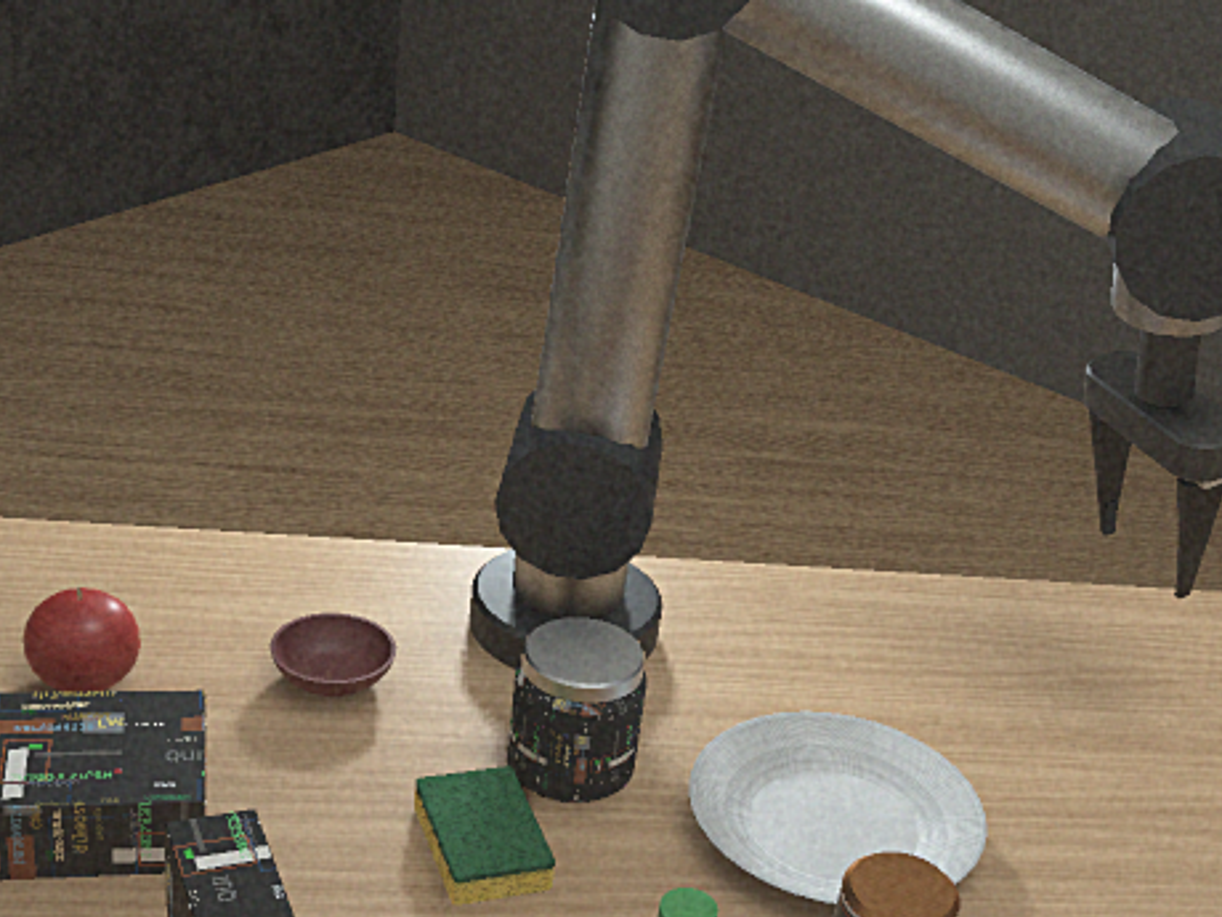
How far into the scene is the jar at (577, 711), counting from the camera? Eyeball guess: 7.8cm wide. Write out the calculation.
Real size ≈ 8.1 cm
Edges: (514, 702), (641, 718)
Apparent size = √((641 - 514)² + (718 - 702)²) = 128 px
Focal length ≈ 1830 px
Distance = focal length · real size / apparent size = 1830 · 8.1 / 128 = 115.8 cm
